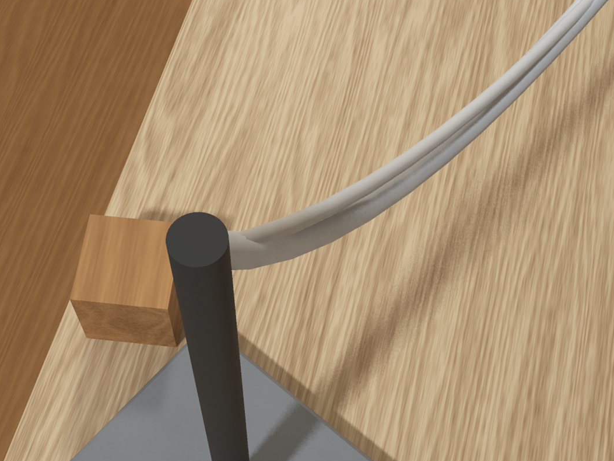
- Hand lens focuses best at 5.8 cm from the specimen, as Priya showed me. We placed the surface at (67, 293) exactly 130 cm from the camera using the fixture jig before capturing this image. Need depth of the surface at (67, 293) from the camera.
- The depth is 130 cm.
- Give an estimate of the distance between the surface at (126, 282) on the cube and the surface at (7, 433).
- Straight line: 89.1 cm.
